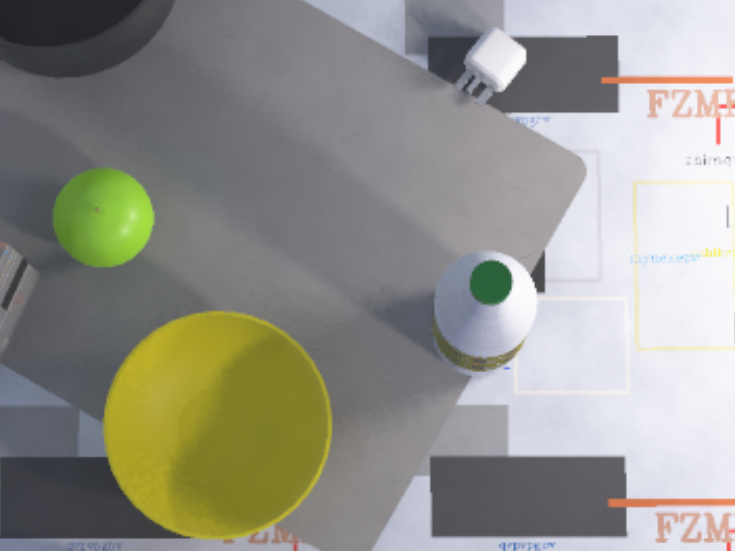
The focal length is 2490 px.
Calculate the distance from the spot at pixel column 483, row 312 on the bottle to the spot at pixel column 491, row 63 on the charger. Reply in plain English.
My estimate is 0.31 m.

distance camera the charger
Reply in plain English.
Around 2.02 m.

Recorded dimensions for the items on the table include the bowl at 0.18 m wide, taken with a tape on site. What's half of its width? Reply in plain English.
That comes to 0.09 m.

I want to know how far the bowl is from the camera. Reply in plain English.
The depth is 2.03 m.

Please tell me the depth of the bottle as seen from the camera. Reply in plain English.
The camera is 1.8 m from the bottle.

